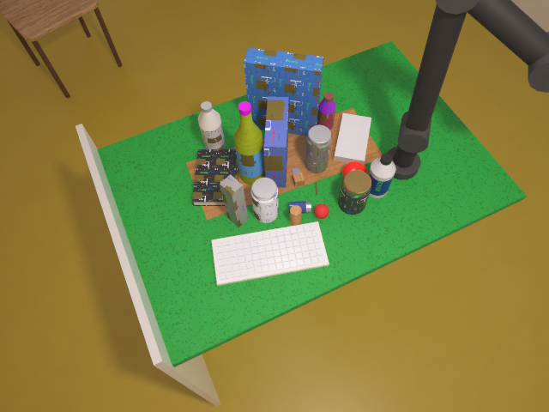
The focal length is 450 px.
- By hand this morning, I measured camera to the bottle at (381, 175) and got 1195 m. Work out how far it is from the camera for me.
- It looks closer to 1195 millimetres, so I'd double-check that 1195 m.
